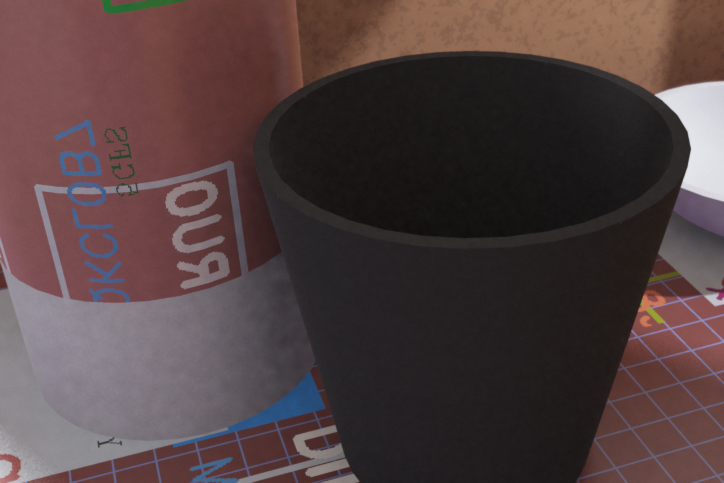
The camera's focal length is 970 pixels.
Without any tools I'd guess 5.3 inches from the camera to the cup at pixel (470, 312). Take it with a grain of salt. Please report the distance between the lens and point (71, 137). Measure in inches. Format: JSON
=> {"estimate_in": 7.2}
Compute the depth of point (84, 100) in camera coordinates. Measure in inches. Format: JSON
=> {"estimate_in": 7.1}
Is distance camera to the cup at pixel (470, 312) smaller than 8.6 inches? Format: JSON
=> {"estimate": true}
